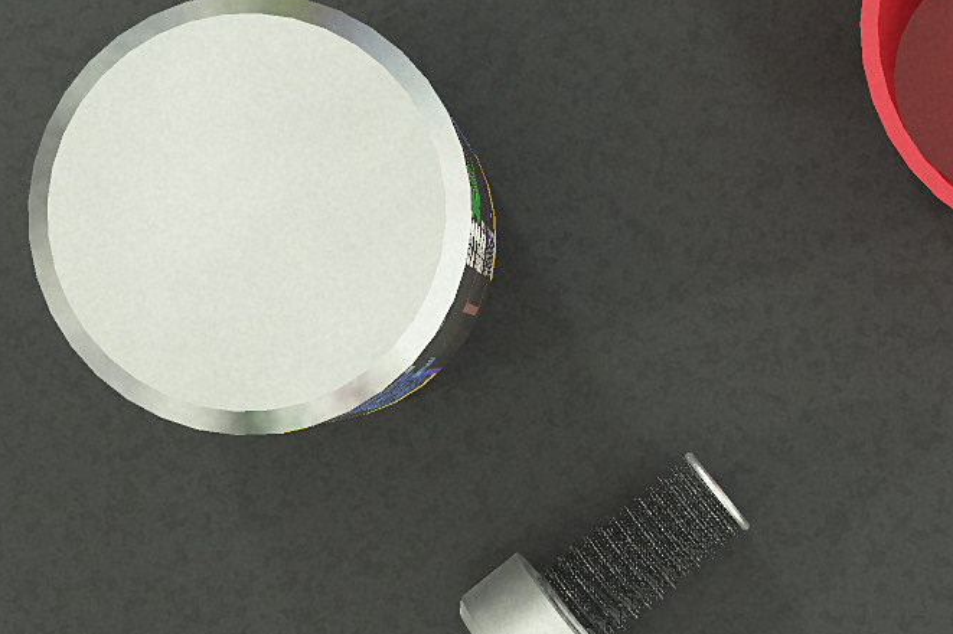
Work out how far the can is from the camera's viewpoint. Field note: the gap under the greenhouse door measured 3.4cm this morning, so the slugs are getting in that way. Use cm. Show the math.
Physical span ≈ 7.3 cm
Opposite edges: (67, 337), (441, 103)
Apparent span = sqrt((441 - 67)^2 + (337 - 103)^2) = 441 px
Focal length ≈ 2780 px
Distance = focal length * physical span / apparent span = 2780 * 7.3 / 441 = 46.0 cm
